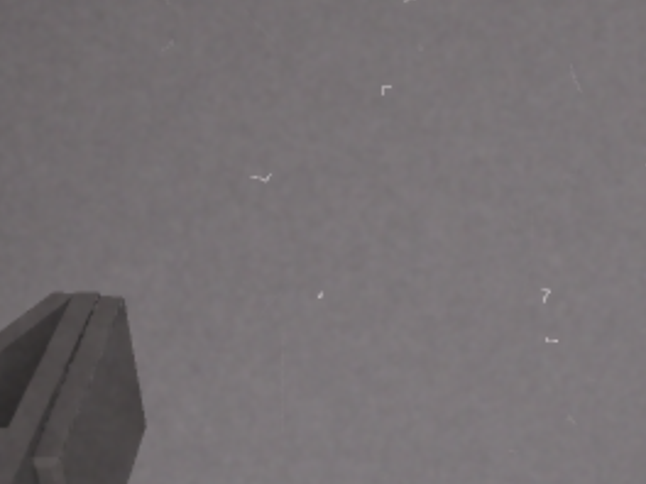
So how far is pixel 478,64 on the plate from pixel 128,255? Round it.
0.05 meters
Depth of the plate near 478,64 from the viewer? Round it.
0.14 meters
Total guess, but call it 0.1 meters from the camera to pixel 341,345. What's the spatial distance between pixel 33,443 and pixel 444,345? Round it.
0.07 meters
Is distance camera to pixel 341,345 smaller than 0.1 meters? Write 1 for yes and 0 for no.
0
